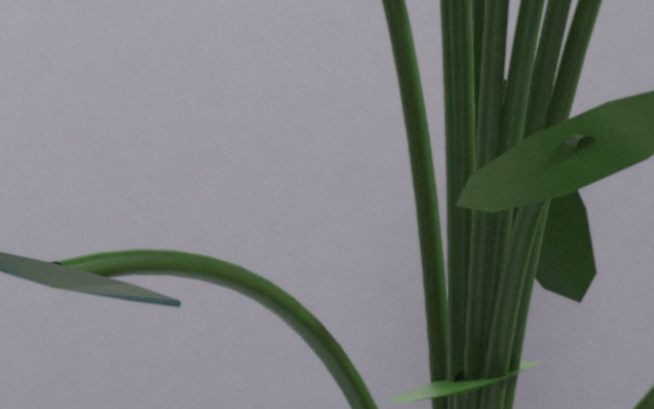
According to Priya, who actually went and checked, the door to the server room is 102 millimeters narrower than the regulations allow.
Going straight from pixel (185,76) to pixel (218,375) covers 274 millimeters.
